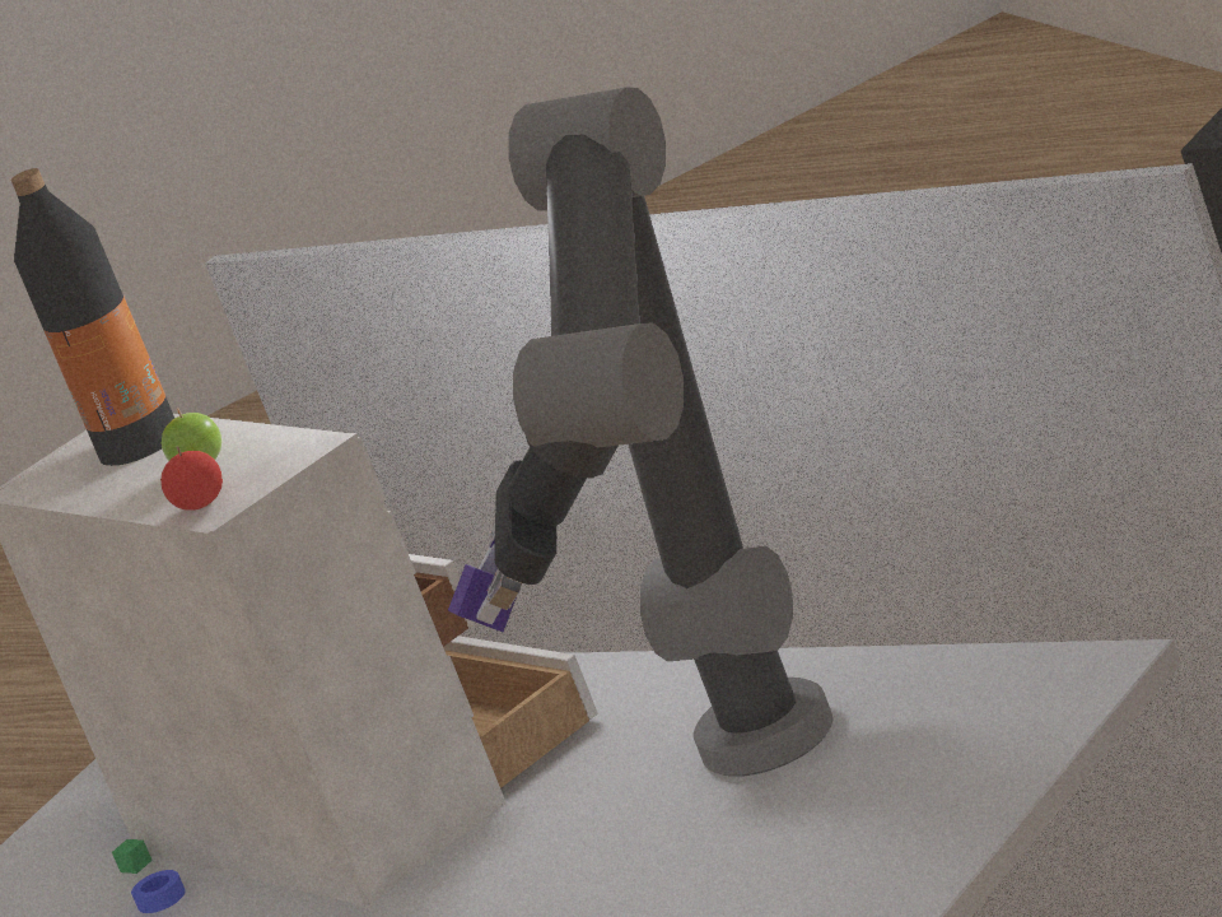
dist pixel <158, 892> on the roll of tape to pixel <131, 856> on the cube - 0.4 ft
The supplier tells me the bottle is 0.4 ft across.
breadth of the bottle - 0.4 ft
